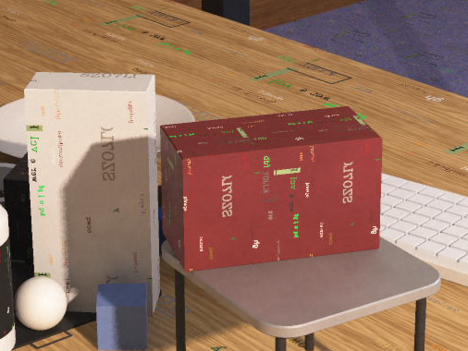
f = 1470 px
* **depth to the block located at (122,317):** 106.4 cm
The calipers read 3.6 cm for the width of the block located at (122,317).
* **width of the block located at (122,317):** 3.6 cm
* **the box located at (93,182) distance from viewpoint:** 110 cm
